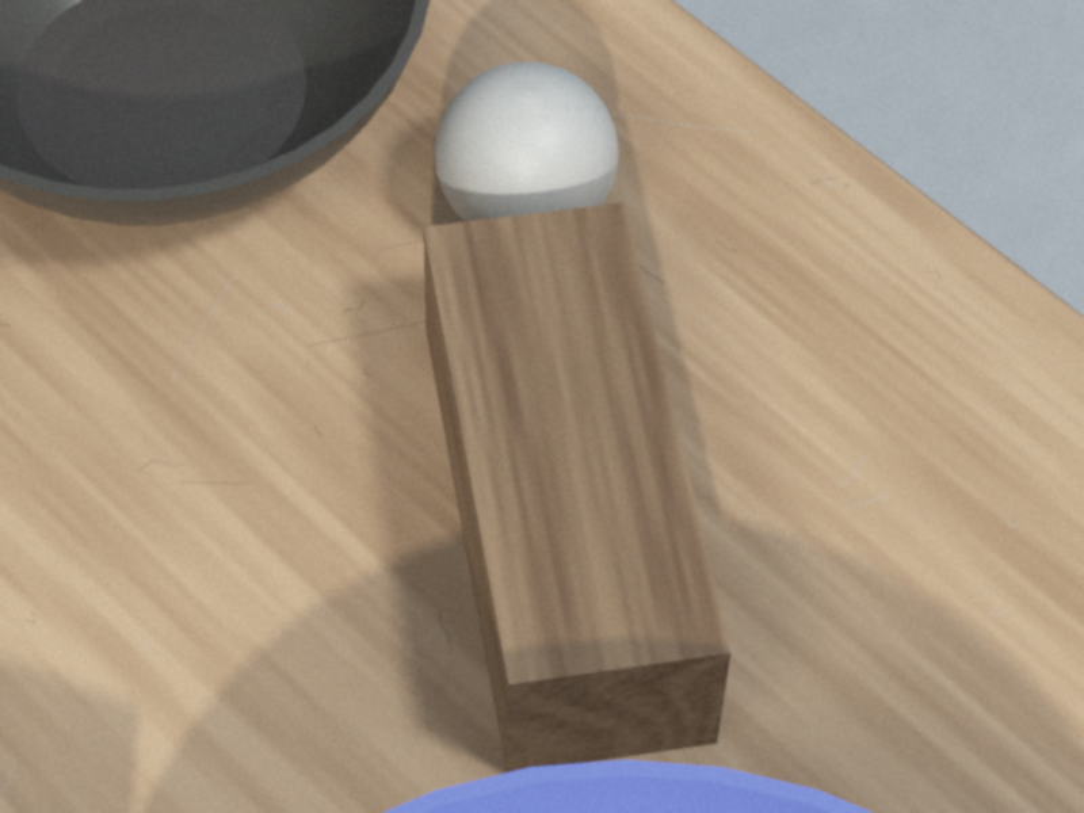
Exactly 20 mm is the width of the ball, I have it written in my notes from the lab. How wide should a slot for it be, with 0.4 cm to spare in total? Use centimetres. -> 2.4 cm.
